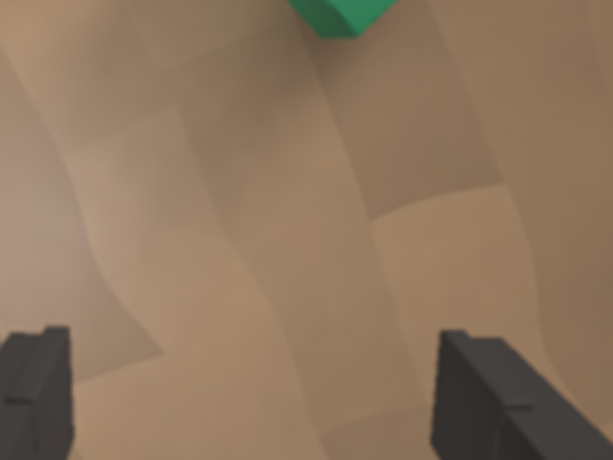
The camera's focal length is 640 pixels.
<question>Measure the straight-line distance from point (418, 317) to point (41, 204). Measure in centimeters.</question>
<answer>17.7cm</answer>
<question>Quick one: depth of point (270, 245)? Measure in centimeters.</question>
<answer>28.9cm</answer>
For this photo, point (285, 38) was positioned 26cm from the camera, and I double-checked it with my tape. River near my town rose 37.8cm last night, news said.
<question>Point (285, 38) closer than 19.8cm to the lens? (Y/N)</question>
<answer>N</answer>
